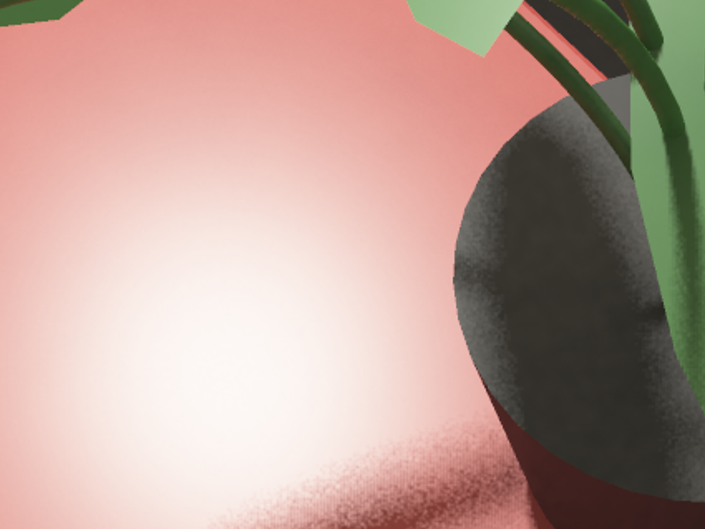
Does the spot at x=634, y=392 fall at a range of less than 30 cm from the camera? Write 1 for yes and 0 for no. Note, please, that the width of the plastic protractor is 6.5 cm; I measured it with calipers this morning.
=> 0
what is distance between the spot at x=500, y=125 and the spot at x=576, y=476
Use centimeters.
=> About 14.7 cm.
